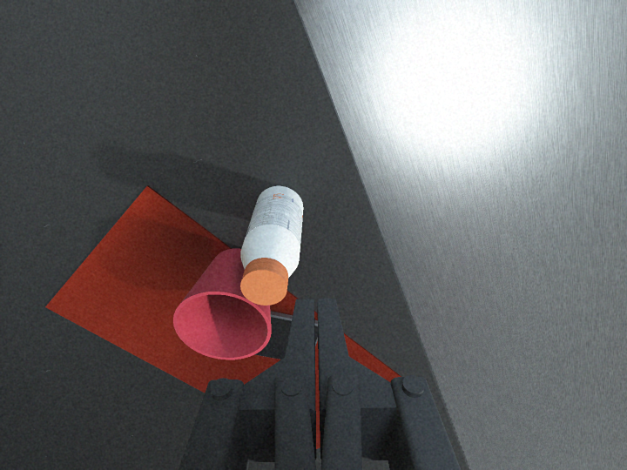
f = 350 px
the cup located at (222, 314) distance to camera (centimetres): 35
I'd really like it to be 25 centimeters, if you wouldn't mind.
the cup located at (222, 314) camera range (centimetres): 35
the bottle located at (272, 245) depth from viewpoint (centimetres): 24
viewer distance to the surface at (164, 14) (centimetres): 24
